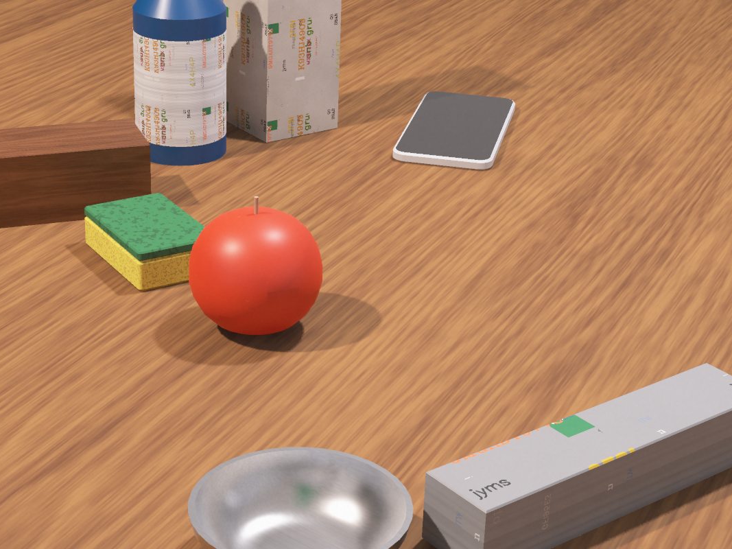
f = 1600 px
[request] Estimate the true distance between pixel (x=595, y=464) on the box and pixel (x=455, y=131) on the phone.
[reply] 544 millimetres.
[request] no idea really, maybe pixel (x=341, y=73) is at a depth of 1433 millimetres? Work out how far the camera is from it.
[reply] 1404 millimetres.
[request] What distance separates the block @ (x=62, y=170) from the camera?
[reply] 1062 millimetres.
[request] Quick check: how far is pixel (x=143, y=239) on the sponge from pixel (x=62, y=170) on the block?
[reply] 109 millimetres.
